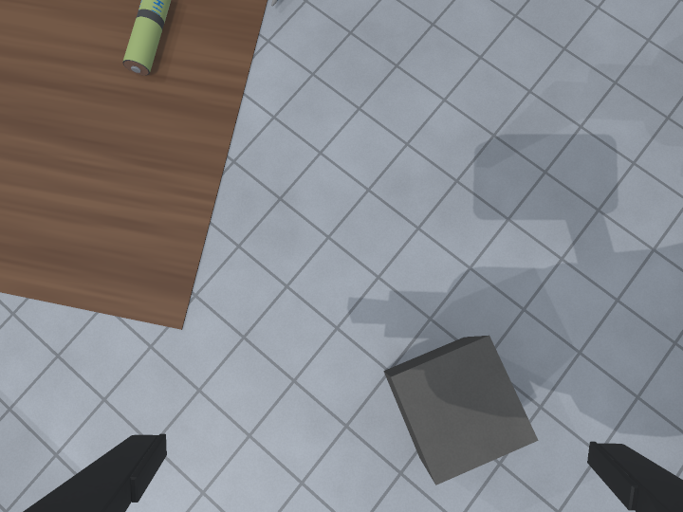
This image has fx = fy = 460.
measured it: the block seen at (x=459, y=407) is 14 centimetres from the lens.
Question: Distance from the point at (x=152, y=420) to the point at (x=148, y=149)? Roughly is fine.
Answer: It comes to 11 centimetres.

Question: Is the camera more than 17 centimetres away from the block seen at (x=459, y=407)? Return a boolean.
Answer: false

